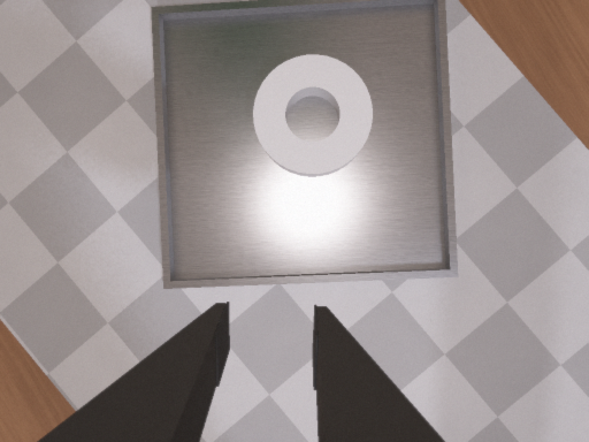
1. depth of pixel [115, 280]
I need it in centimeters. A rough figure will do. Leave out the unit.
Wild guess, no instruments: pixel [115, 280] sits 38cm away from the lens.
29
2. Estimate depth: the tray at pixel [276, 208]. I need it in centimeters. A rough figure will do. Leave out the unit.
28
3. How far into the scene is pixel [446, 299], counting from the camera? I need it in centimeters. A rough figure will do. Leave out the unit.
28
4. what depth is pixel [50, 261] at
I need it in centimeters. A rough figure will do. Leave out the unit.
29
